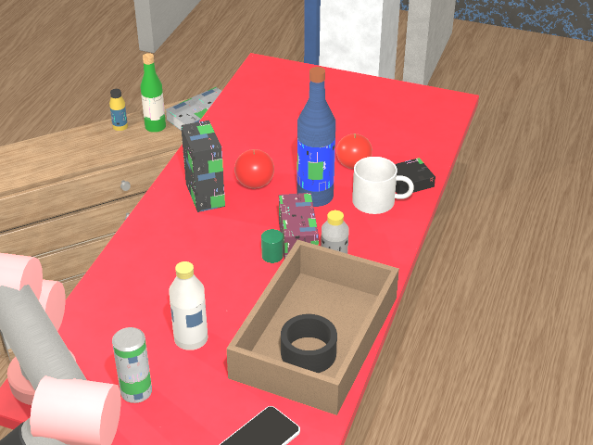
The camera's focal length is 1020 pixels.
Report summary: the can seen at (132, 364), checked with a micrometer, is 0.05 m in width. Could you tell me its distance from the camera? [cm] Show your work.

True size = 5.0 cm (as stated)
Edges: (117, 367), (147, 362)
Size in pixels = sqrt((147 - 117)^2 + (367 - 362)^2) = 30 px
Depth = focal length * true size / size in pixels = 1020 * 5.0 / 30 = 170.0 cm
